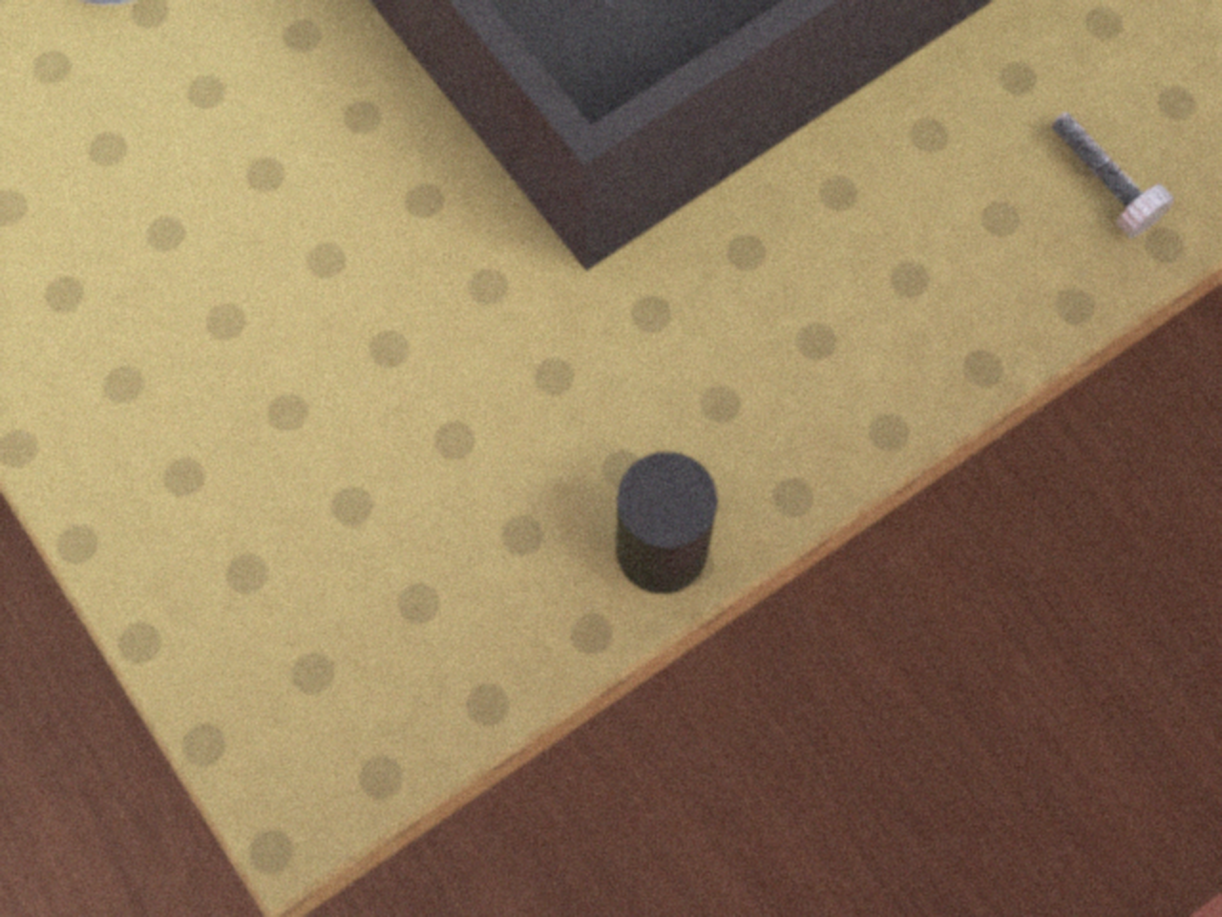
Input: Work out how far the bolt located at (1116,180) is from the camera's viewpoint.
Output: 620 mm
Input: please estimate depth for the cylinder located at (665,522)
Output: 537 mm
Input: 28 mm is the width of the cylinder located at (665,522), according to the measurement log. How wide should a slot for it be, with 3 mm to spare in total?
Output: 31 mm
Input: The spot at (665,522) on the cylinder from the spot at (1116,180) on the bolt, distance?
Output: 209 mm
